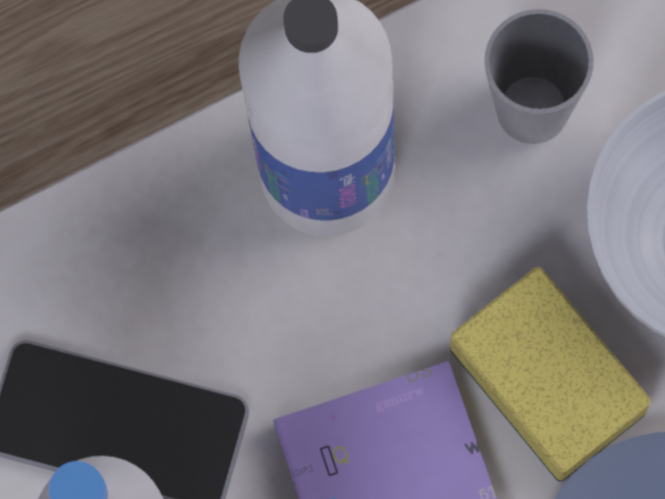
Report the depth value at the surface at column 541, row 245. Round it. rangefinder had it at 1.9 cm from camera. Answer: 1.9 cm can't be right. It looks like about 1.9 m.
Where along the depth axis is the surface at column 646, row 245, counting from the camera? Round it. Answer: ~1.9 m
